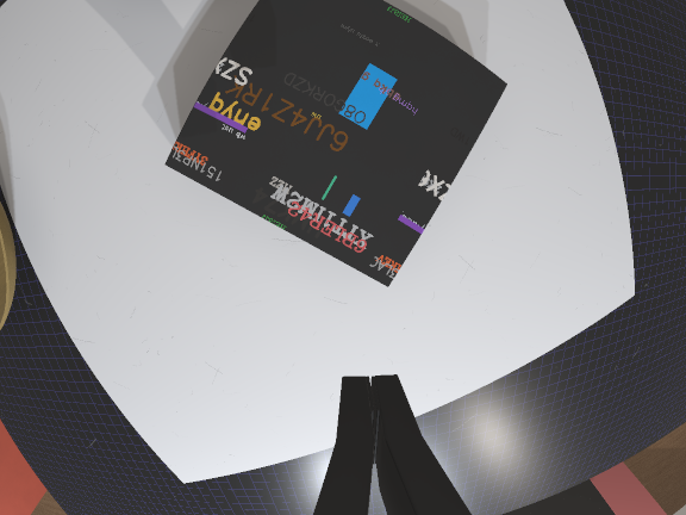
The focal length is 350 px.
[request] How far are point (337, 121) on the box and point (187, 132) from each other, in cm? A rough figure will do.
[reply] 7 cm
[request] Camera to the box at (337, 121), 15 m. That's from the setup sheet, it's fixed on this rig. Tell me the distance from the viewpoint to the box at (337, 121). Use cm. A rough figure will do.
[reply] That 15 m doesn't fit this picture. I'd estimate 15 cm.
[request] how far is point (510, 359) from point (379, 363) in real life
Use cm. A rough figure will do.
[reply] 10 cm
